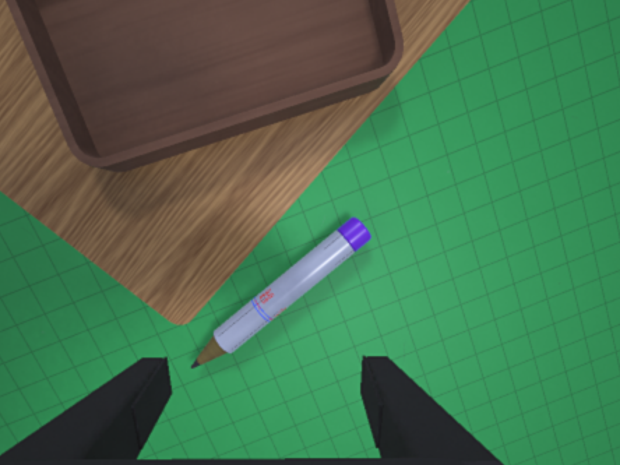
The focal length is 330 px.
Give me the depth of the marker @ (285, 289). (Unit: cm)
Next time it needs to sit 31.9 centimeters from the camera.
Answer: 17.4
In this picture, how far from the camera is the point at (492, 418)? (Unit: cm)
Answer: 21
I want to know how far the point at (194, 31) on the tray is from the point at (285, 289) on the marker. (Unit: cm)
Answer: 14
